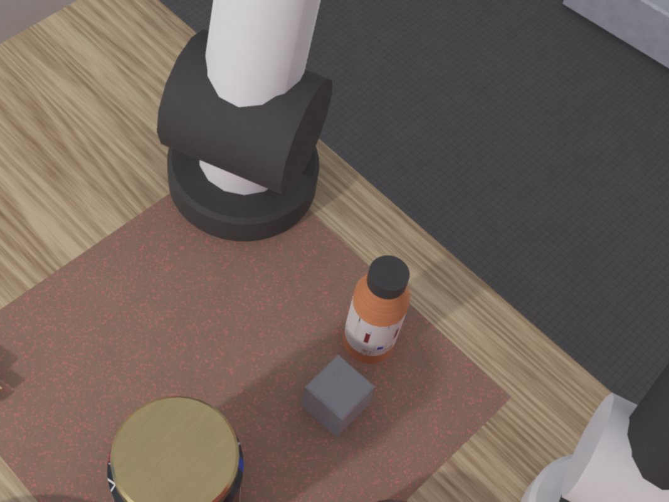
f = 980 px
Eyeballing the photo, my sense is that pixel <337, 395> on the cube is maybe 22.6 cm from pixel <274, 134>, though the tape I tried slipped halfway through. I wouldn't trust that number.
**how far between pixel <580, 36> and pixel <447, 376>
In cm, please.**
153.7 cm

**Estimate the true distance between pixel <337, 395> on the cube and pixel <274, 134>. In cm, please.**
20.3 cm

